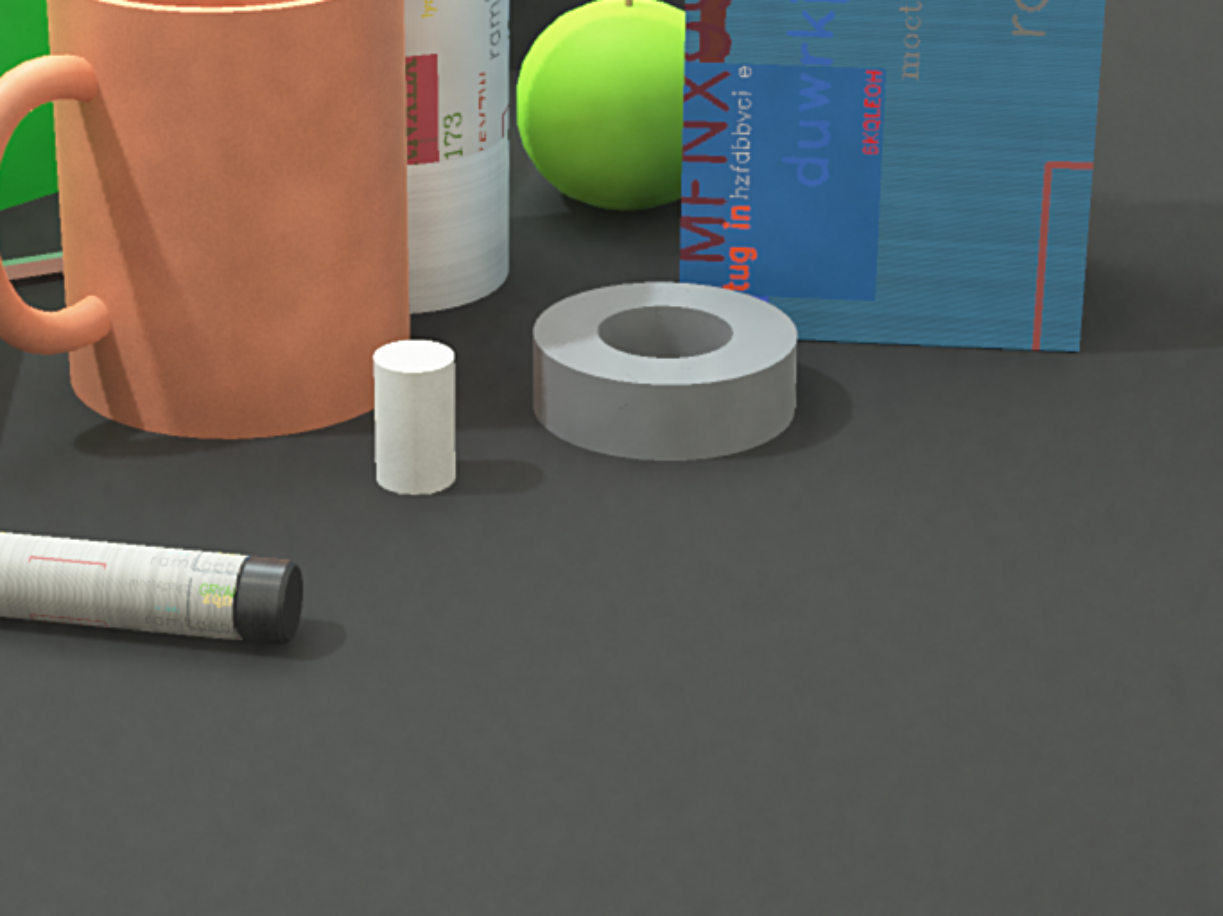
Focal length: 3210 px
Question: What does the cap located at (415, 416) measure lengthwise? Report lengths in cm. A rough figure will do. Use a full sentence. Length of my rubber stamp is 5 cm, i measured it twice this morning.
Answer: The true length of the cap located at (415, 416), not its pixel size, is 3 cm.

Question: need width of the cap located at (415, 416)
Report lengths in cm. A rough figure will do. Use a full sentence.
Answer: The width of the cap located at (415, 416) is 2 cm.

